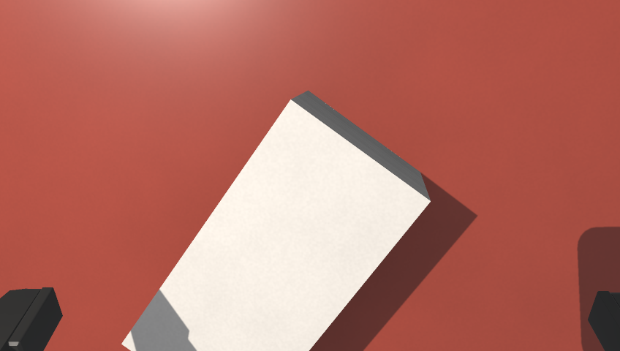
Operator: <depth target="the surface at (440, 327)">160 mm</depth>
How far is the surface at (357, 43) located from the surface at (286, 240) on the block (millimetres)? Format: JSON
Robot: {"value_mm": 56}
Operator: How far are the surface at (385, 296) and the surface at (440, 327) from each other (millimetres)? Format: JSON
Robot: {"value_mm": 19}
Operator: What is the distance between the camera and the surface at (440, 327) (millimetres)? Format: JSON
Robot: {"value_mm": 160}
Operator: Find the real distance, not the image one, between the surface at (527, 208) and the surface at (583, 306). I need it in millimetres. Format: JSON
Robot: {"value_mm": 33}
